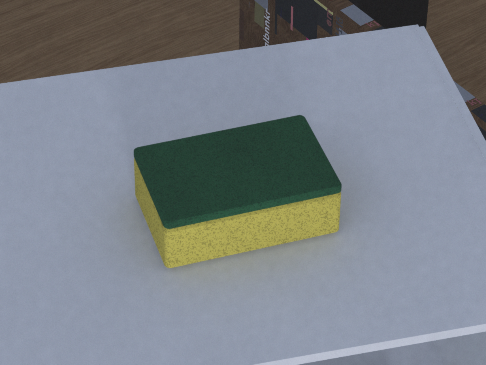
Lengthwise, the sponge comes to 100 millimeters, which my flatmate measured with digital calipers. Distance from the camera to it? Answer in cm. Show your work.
Real span = 10.0 cm (from the question)
Opposite edges: (142, 210), (333, 168)
Span in the image = sqrt((333 - 142)**2 + (210 - 168)**2) = 196 px
Focal length ~ 1780 px
Distance from the camera = focal length * real span / span in the image = 1780 * 10.0 / 196 = 90.8 cm
